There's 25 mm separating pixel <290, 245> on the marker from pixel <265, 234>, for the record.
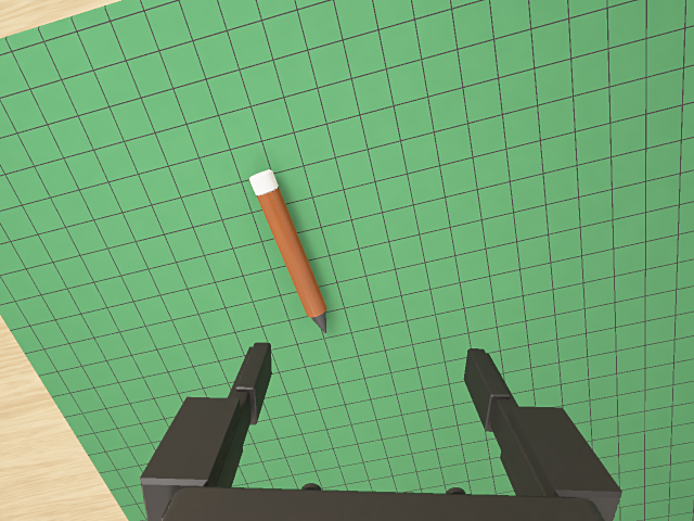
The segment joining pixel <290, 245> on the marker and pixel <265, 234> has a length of 25 mm.
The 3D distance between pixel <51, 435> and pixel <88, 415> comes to 1181 mm.
